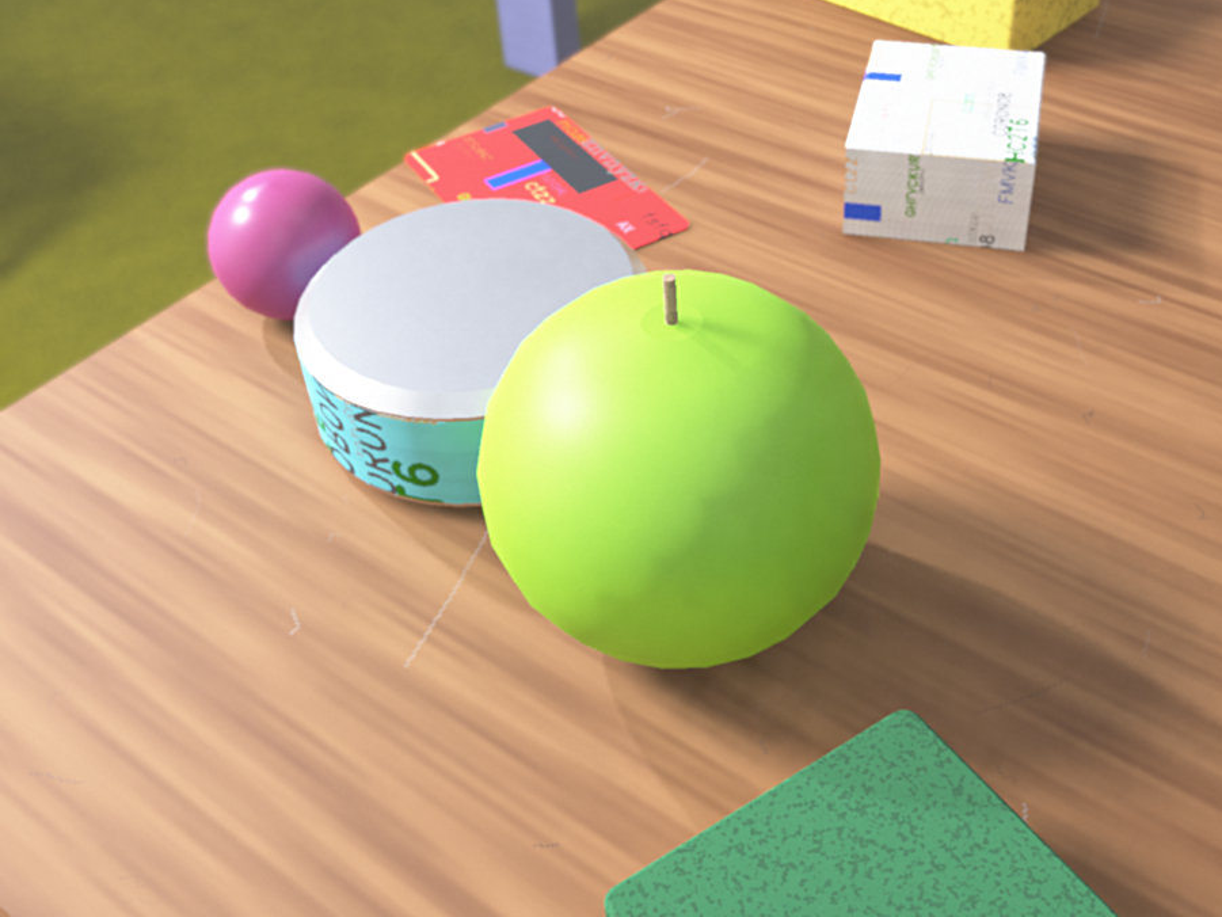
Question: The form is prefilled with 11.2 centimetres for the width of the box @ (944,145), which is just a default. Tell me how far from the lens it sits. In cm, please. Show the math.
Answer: Actual size ≈ 5.1 cm
Opposite edges: (849, 135), (1035, 152)
Size in pixels = √((1035 − 849)² + (152 − 135)²) = 187 px
Focal length ≈ 1460 px
Depth = focal length × actual size / size in pixels = 1460 × 5.1 / 187 = 39.8 cm
